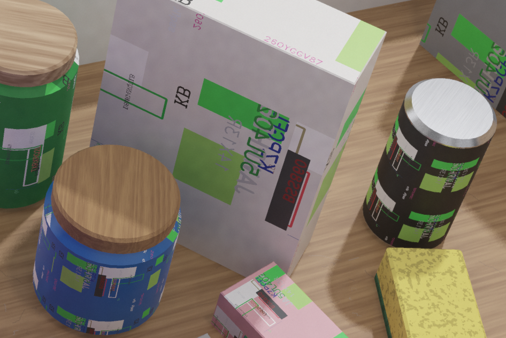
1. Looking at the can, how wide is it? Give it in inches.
2.6 inches.
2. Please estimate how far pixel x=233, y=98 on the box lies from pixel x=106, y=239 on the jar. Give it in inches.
4.8 inches.
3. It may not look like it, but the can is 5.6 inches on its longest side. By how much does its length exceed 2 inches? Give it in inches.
3.6 inches.
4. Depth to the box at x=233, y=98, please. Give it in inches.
40 inches.
